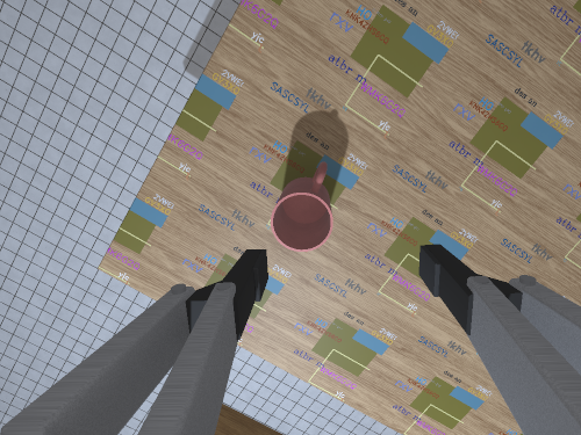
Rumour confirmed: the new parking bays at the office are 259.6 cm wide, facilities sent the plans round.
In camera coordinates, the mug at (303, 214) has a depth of 49.1 cm.
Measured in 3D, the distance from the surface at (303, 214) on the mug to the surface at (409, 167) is 18.1 cm.
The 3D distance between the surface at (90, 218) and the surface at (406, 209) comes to 122.5 cm.
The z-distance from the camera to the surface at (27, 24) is 106.3 cm.
